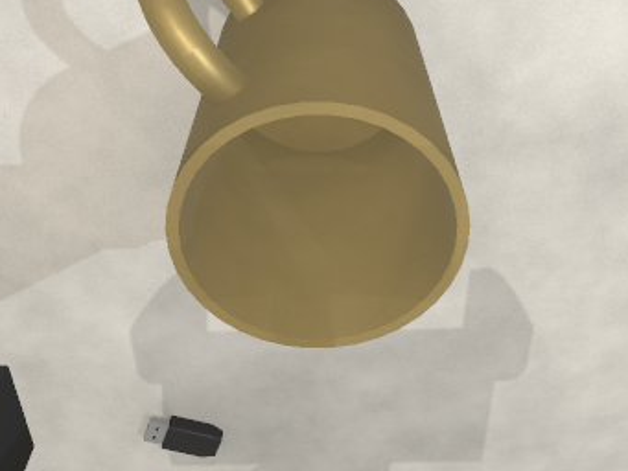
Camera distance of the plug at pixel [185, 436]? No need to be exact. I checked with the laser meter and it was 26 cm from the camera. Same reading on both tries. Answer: 26 cm from the camera.
